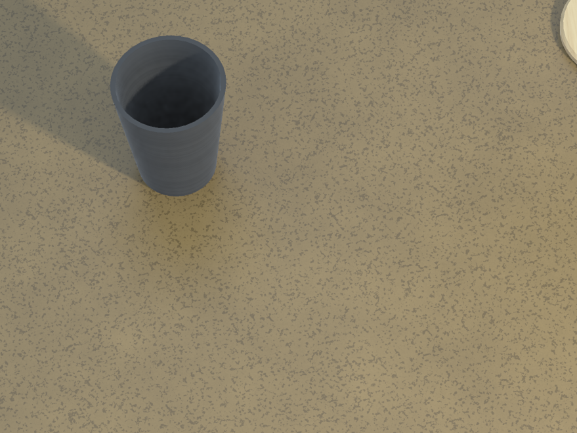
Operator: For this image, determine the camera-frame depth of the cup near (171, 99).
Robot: Approximately 1.79 metres.
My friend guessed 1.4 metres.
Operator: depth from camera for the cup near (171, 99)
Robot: Approximately 1.79 metres.
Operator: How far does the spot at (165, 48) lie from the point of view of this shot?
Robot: Approximately 1.75 metres.
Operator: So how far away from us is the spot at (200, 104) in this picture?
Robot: Approximately 1.79 metres.
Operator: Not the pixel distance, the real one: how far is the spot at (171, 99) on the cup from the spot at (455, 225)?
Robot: Approximately 0.19 metres.
